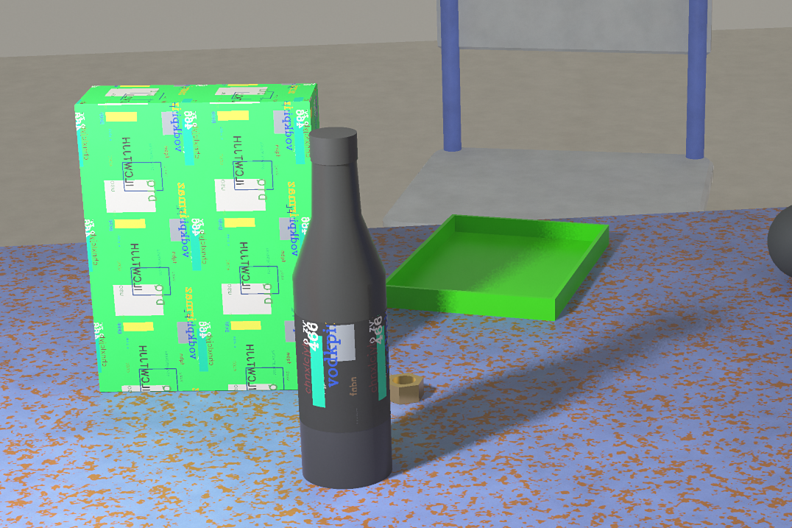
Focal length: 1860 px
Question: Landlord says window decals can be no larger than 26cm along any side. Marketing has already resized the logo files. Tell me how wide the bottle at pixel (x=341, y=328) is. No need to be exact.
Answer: 6cm

